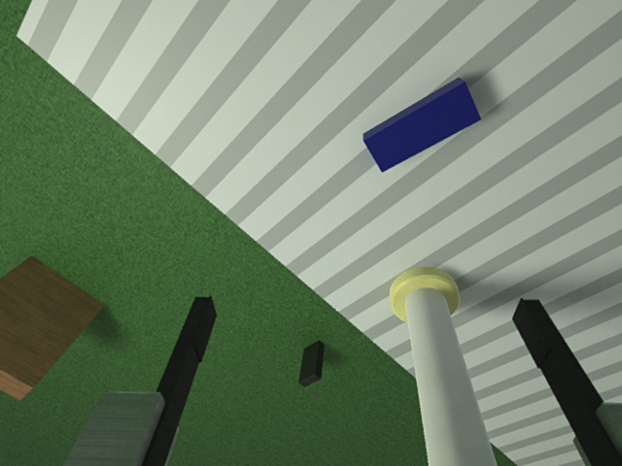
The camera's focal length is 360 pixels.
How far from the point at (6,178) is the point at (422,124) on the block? About 71.9 inches apart.
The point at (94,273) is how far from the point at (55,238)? The distance is about 9.1 inches.
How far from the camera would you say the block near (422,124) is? Its depth is about 14 inches.
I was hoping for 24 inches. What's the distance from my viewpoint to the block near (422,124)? Estimated at 14 inches.
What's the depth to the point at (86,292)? It's 72.1 inches away.
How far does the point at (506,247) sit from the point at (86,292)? approx 77.8 inches
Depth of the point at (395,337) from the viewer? I'd say 21.6 inches.
